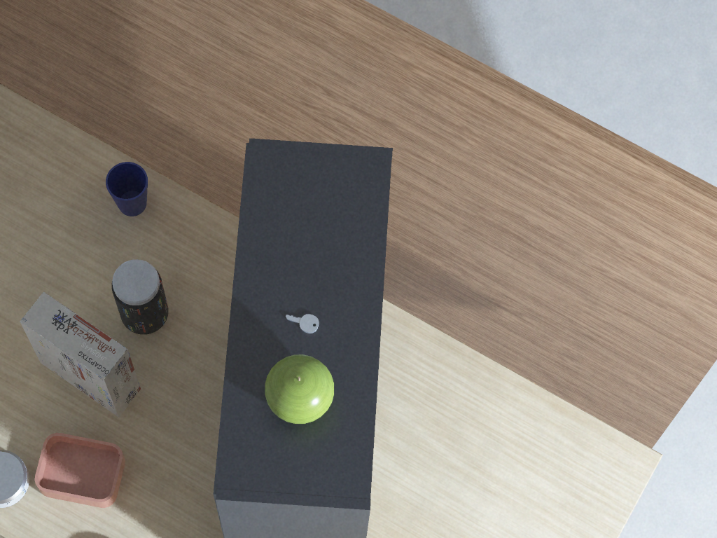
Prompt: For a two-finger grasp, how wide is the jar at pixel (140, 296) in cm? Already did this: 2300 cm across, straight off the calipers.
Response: 2300 cm can't be right. It looks like about 8 cm.

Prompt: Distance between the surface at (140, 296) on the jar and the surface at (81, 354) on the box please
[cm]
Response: Approximately 14 cm

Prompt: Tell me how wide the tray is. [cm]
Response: Approximately 13 cm

